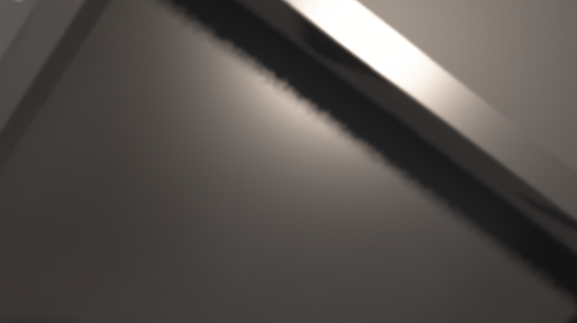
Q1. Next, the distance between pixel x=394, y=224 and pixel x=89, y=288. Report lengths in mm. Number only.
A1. 99

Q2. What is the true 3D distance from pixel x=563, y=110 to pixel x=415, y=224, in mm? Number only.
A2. 56

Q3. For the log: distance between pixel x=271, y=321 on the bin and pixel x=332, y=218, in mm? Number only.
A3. 40

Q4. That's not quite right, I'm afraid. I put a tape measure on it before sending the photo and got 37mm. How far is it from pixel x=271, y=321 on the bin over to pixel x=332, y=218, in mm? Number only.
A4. 37

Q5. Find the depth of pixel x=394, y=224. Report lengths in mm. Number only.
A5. 210

